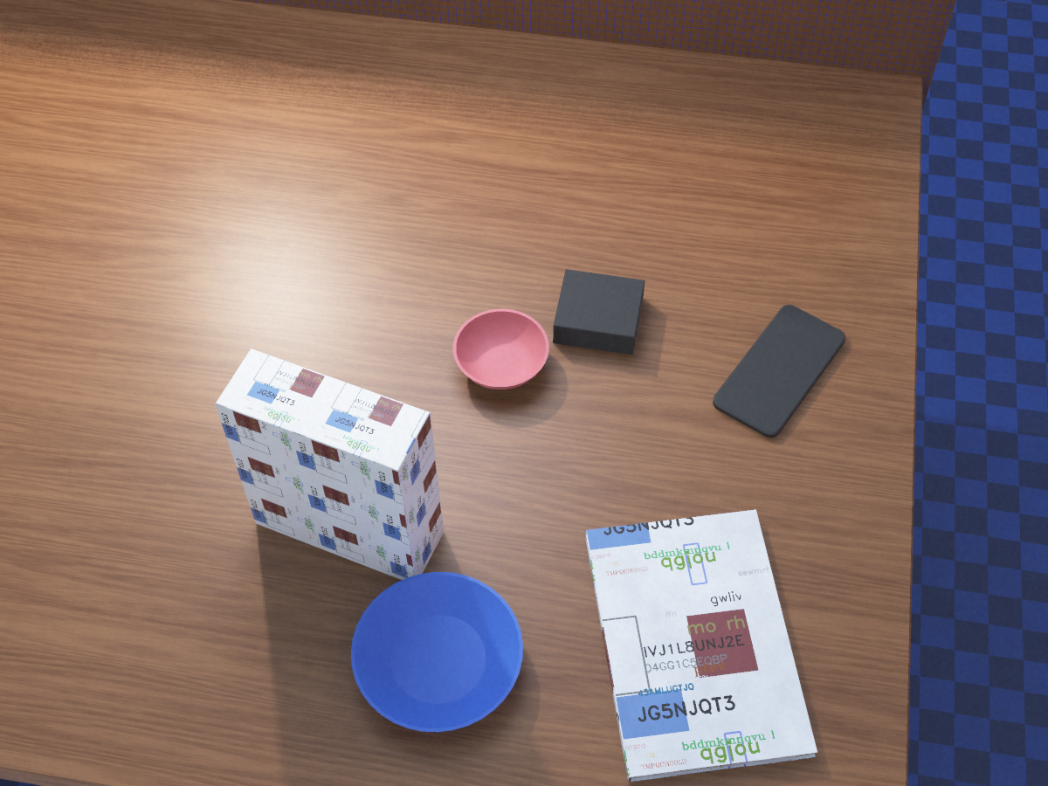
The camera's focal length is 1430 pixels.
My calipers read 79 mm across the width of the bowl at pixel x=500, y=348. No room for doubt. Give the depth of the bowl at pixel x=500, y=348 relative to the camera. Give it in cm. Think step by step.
True size = 7.9 cm, as given
Edge pixels: (453, 349), (548, 349)
Size in the image = 548 - 453 = 95 px
Distance = focal length · true size / size in the image = 1430 · 7.9 / 95 = 118.9 cm
